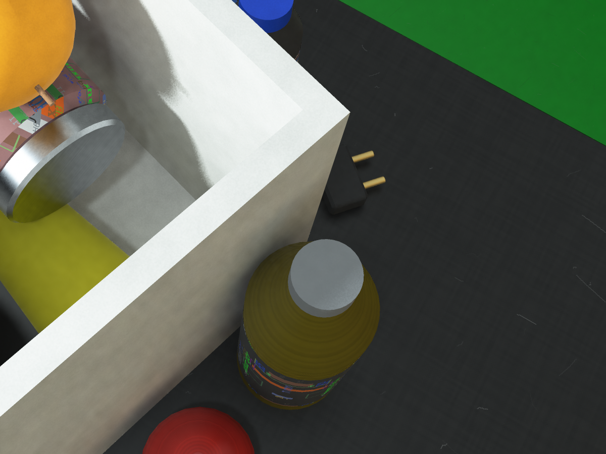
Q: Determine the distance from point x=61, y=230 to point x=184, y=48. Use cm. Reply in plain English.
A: Around 13.7 centimeters, point to point.
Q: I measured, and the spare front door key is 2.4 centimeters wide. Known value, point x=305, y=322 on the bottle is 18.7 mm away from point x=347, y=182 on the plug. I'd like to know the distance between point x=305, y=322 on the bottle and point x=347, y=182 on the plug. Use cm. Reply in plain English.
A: I think there's been a mix-up: it looks like 18.7 centimeters, not 18.7 mm.
